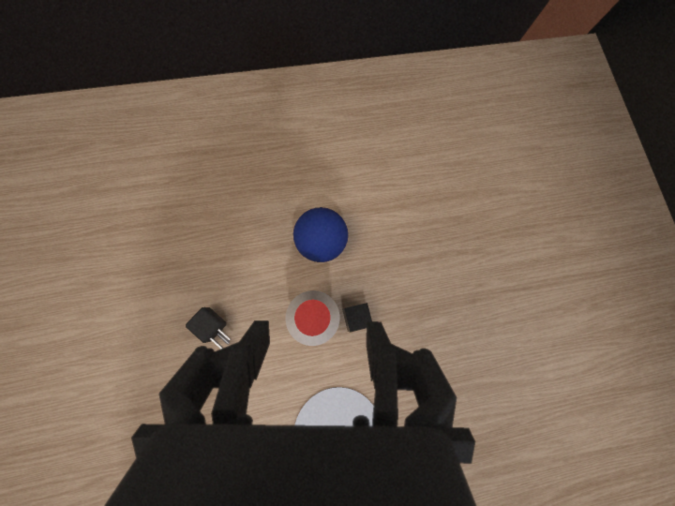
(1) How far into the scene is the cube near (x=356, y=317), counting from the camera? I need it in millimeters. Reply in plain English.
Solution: Relative to the camera, the cube near (x=356, y=317) sits at a depth of 367 mm.
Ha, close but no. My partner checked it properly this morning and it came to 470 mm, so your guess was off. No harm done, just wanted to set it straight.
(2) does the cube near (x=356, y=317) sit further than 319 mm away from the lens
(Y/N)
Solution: Y
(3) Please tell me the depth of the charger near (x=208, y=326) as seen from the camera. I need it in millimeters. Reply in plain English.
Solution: The camera is separated from the charger near (x=208, y=326) by 454 mm.
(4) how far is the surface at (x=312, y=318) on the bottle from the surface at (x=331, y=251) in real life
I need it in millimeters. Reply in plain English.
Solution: Straight-line distance, the surface at (x=312, y=318) on the bottle to the surface at (x=331, y=251): 143 mm.
